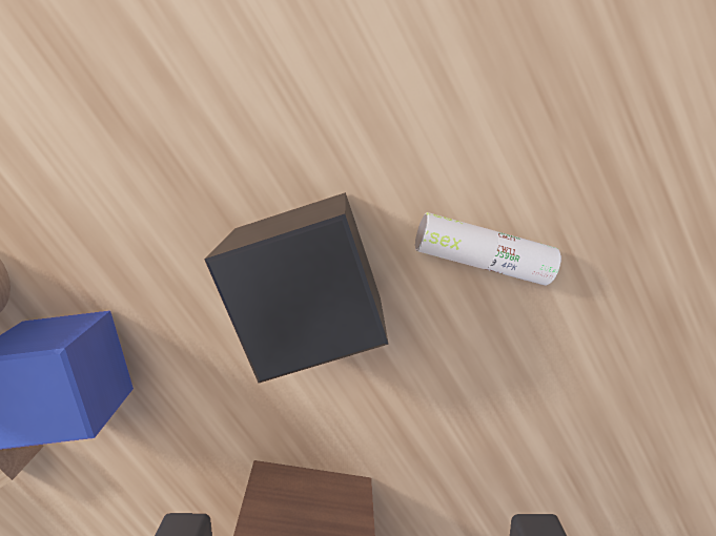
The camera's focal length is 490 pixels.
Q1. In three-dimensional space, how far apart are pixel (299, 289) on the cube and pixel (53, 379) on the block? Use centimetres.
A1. Approximately 8.8 centimeters.

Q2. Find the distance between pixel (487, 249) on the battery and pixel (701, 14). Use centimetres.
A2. Approximately 10.4 centimeters.

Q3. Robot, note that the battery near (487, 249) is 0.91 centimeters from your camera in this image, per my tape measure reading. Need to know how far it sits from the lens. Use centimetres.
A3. That 0.91 centimeters doesn't fit this picture. I'd estimate 16.9 centimeters.

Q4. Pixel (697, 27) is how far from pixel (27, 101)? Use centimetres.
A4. Approximately 22.6 centimeters.

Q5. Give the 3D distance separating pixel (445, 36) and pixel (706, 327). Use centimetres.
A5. Approximately 15.3 centimeters.

